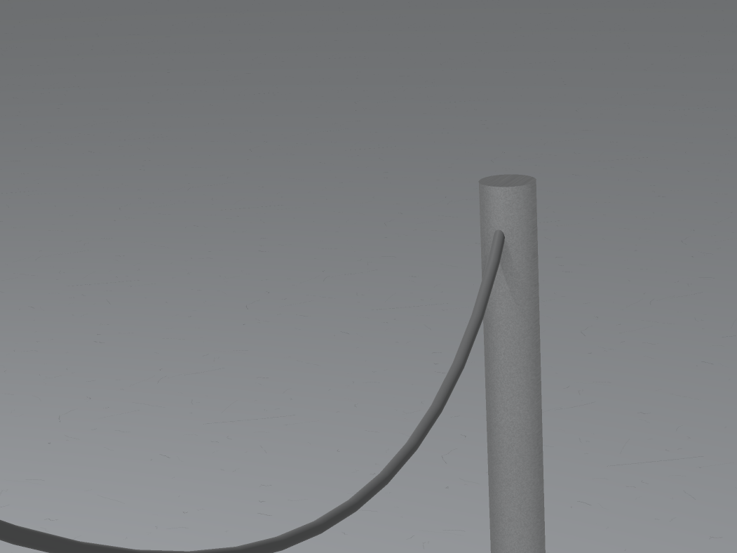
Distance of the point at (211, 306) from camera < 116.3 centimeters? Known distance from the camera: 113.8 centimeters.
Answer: Yes.
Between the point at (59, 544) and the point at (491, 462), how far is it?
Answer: Roughly 22.4 centimeters.
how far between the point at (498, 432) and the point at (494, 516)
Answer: Roughly 2.4 centimeters.
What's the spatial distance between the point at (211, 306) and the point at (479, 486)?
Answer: Roughly 32 centimeters.
